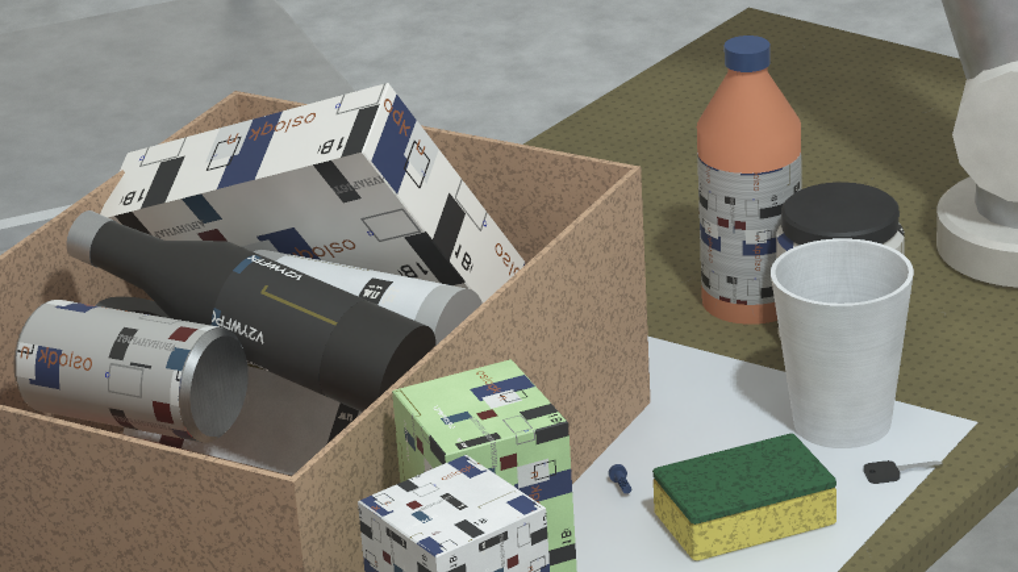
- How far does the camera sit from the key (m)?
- Looks like 1.84 metres.
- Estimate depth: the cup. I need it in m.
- The depth is 1.82 metres.
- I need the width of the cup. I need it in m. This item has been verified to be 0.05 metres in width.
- 0.05 metres wide.
